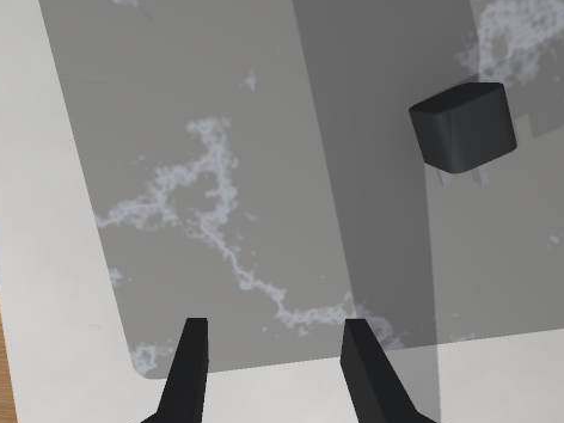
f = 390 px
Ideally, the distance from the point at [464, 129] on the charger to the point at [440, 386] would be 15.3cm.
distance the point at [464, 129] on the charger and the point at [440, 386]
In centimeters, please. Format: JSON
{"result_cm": 20.9}
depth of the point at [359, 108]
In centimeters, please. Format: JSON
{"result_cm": 23.3}
